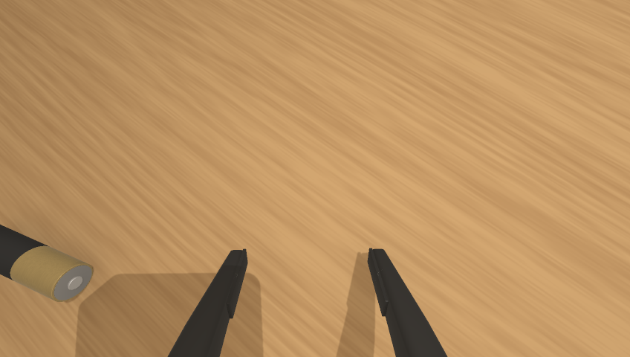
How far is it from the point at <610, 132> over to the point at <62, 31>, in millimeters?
~366 millimeters
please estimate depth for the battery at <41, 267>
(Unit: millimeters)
~140 millimeters
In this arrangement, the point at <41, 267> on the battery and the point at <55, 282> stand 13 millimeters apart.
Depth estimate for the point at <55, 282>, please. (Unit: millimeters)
~140 millimeters
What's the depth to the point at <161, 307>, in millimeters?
~153 millimeters
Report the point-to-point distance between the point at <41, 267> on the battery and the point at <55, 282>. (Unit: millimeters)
13 millimeters
